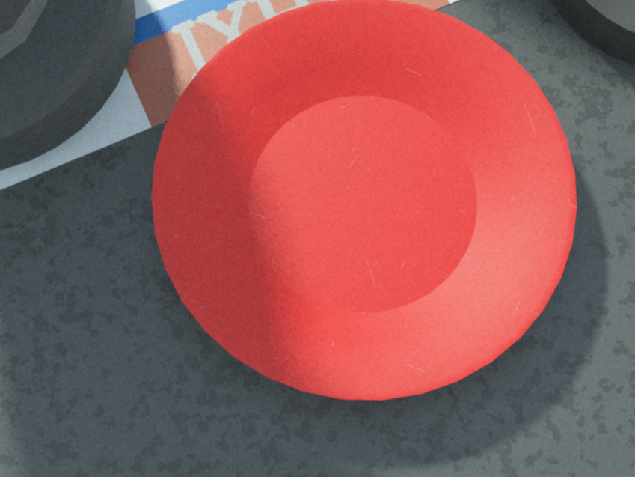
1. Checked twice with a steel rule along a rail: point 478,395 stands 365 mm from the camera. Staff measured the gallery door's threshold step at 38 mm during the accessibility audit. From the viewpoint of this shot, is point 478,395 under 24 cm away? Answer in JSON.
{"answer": false}
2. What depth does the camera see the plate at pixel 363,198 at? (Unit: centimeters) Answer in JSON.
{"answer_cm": 38.4}
